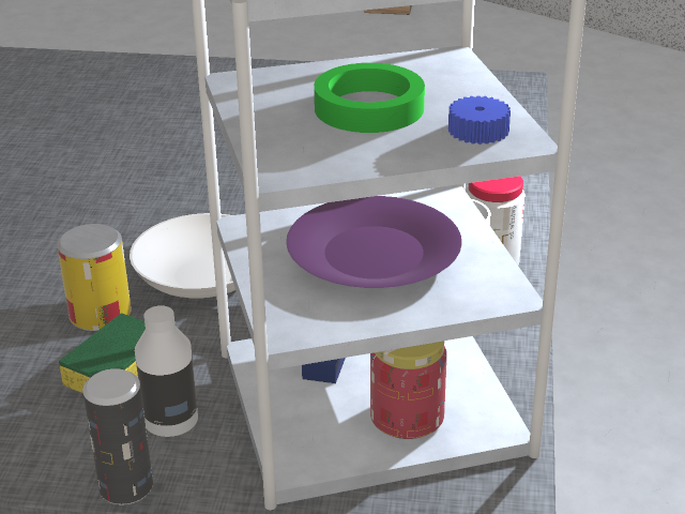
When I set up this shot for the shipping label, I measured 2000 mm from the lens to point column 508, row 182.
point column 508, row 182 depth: 2000 mm
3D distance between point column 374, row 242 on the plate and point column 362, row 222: 53 mm
